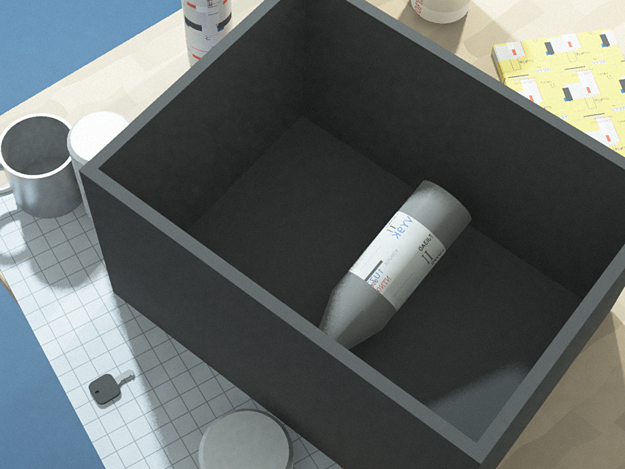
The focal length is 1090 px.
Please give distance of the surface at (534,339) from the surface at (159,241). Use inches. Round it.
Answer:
16 inches or so.
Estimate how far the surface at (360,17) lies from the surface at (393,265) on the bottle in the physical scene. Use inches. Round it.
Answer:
About 9 inches apart.
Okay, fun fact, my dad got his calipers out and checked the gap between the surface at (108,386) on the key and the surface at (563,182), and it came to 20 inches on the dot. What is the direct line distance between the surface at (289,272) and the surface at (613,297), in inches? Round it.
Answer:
Straight line: 14 inches.
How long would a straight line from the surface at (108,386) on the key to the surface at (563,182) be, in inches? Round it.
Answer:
According to the information above, 20 inches.
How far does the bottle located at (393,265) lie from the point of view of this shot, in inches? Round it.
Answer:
That's 44 inches.
